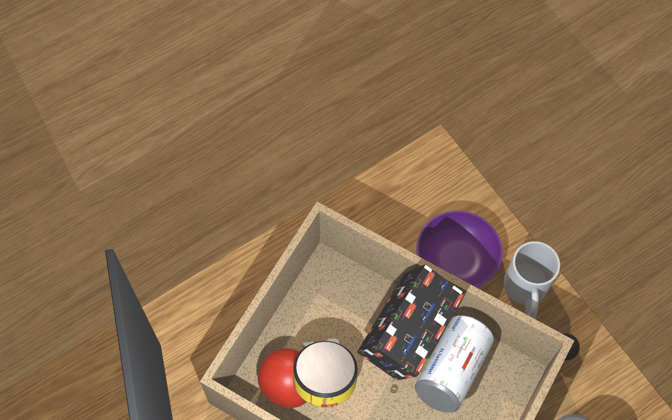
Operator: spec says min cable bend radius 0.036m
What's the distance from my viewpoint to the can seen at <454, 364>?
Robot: Around 1.39m.
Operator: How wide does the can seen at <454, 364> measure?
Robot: Roughly 0.06m.
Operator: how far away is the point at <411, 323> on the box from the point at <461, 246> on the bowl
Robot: About 0.25m, straight-line.
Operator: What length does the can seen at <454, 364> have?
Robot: I'd put the can seen at <454, 364> at 0.13m.
